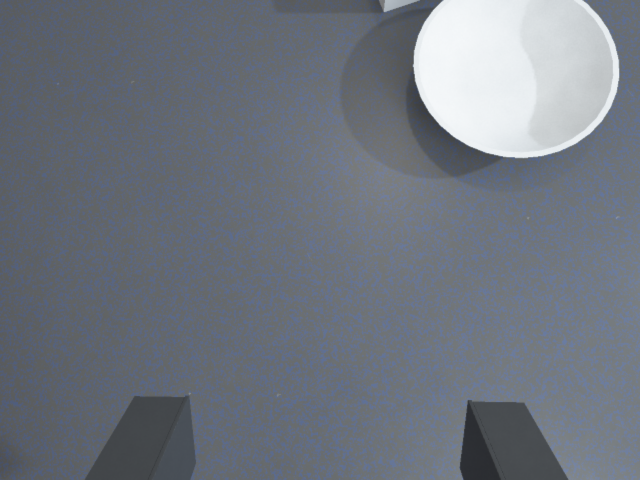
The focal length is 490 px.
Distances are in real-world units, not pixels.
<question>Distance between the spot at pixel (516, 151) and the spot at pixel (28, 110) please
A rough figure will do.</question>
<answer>0.3 metres.</answer>
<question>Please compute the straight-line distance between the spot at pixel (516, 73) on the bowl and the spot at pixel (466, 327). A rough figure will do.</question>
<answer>0.16 metres.</answer>
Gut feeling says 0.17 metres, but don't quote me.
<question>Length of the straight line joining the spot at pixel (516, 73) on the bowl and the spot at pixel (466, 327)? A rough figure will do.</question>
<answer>0.16 metres.</answer>
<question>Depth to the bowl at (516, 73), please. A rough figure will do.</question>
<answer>0.3 metres.</answer>
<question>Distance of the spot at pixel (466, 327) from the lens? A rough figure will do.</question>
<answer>0.27 metres.</answer>
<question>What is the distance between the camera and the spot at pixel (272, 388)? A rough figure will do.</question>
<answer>0.27 metres.</answer>
